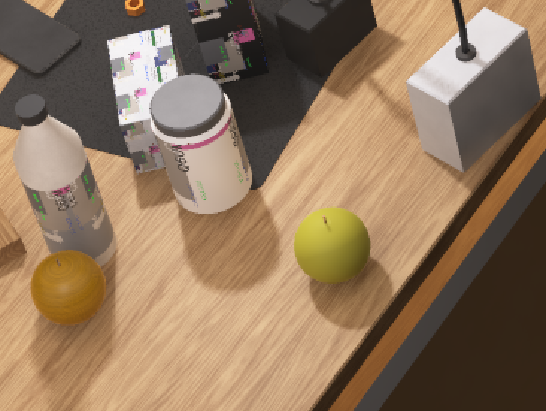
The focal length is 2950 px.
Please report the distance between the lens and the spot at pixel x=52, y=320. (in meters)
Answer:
2.92
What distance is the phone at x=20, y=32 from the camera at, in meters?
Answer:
3.22
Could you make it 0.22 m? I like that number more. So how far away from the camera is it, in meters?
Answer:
3.22
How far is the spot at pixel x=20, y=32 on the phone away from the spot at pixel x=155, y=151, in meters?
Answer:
0.28
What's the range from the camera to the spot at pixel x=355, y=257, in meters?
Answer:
2.87
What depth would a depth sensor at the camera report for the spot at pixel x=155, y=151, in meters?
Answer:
3.04
